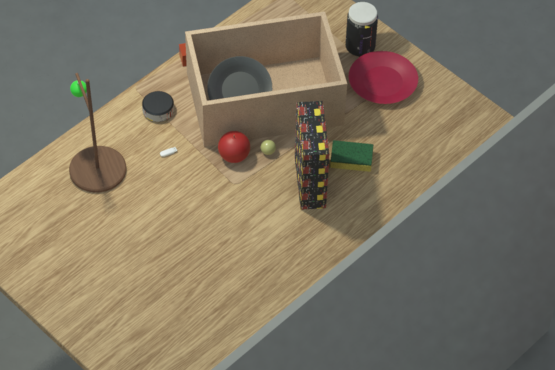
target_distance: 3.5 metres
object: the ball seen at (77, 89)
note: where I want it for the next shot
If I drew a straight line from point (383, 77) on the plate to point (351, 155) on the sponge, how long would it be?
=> 0.3 metres
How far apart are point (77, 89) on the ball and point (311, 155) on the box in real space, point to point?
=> 0.6 metres
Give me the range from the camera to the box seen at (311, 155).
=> 4.1 metres
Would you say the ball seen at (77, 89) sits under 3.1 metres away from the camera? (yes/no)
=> No
